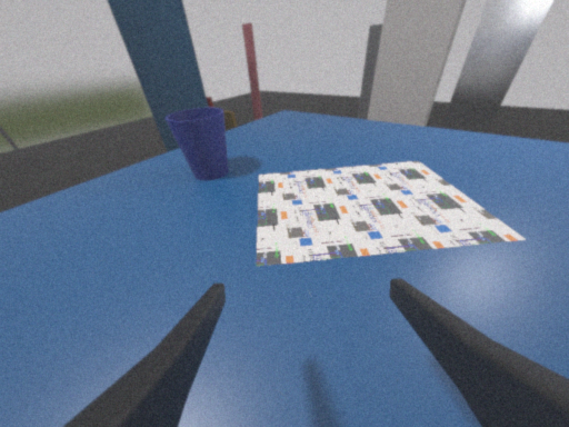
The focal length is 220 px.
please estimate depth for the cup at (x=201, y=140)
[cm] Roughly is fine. about 34 centimetres
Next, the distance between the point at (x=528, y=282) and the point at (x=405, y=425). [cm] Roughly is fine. about 18 centimetres
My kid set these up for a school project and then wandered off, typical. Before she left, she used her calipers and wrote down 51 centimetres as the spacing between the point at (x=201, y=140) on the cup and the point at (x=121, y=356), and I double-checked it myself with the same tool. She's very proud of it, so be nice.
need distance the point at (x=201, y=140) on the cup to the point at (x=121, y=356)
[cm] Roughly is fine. 51 centimetres
